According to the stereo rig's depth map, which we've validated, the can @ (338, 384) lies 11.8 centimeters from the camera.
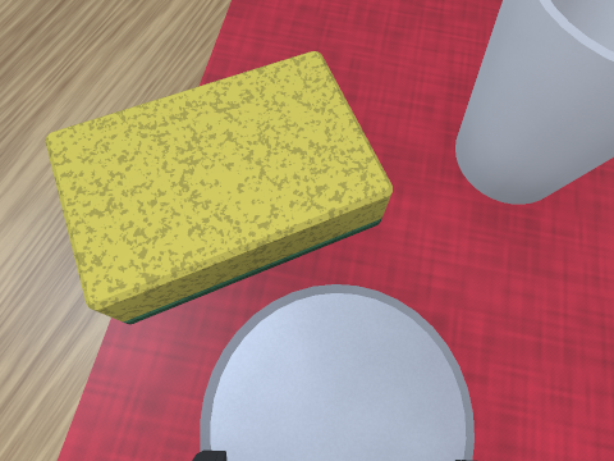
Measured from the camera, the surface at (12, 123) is 18.6 centimeters away.
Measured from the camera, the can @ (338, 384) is 11.8 centimeters away.
